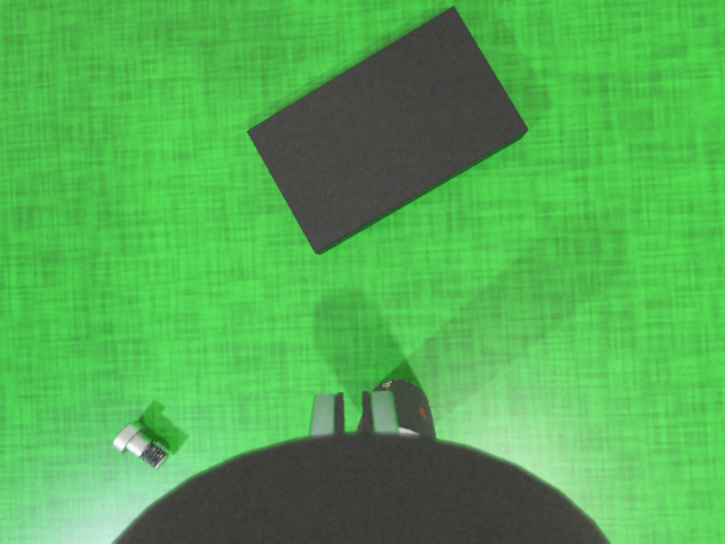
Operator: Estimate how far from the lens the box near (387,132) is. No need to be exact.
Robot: 37cm
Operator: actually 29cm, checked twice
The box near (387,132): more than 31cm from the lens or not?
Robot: no
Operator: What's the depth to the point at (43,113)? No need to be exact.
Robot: 33cm
